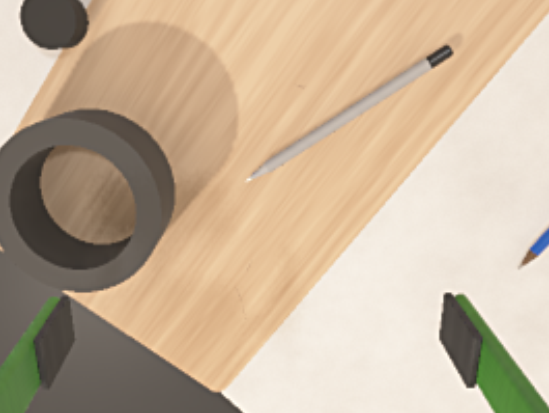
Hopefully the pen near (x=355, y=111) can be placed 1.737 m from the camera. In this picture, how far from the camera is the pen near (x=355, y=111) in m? 0.367 m.
